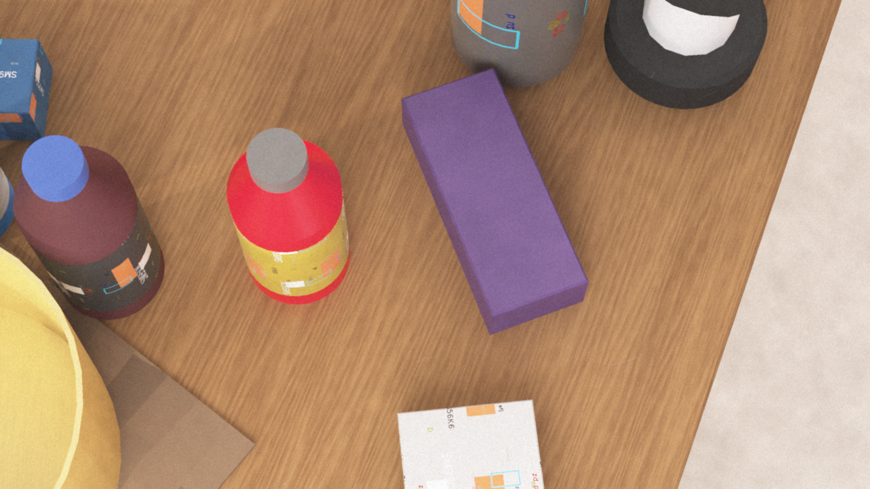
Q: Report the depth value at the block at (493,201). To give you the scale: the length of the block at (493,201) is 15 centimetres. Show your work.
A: True span ≈ 15.0 cm (given)
Edges: (446, 83), (542, 316)
Span in the image = √((542 − 446)² + (316 − 83)²) = 252 px
Focal length ≈ 1540 px
Distance = focal length × true span / span in the image = 1540 × 15.0 / 252 = 91.7 cm
